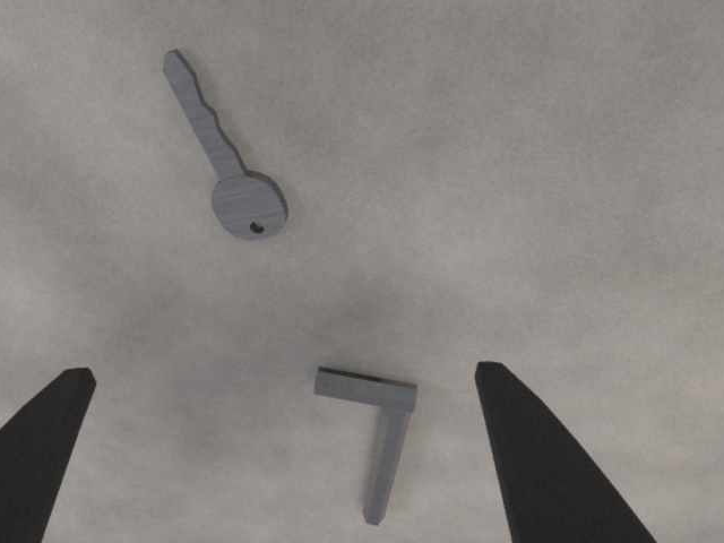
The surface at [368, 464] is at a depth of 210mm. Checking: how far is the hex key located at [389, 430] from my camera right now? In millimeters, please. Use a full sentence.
Relative to the camera, the hex key located at [389, 430] sits at a depth of 183mm.
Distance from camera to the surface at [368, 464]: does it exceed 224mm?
no
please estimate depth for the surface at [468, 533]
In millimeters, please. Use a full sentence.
The surface at [468, 533] has a depth from the camera of 230mm.
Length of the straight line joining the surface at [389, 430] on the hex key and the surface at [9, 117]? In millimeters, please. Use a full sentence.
Measured point to point, the surface at [389, 430] on the hex key and the surface at [9, 117] are 137mm apart.
